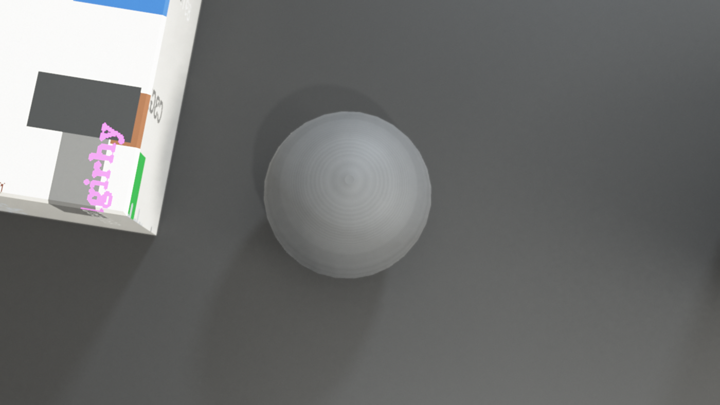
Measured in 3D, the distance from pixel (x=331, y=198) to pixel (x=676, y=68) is 11 centimetres.
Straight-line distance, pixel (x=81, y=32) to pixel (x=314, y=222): 6.8 centimetres.
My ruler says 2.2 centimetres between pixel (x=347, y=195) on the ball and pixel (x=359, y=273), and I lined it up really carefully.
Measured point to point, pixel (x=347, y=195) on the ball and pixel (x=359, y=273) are 2.2 centimetres apart.
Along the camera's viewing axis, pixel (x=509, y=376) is 23.1 centimetres out.
